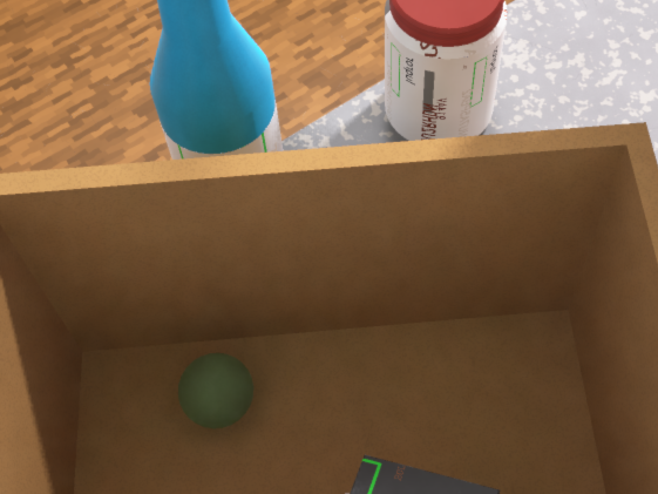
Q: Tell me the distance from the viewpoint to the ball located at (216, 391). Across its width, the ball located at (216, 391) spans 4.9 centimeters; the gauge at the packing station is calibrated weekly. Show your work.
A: Physical span ~ 4.9 cm (given)
Edge pixels: (178, 390), (252, 390)
Apparent span = 252 - 178 = 74 px
Focal length ~ 1020 px
Depth = focal length * physical span / apparent span = 1020 * 4.9 / 74 = 67.5 cm
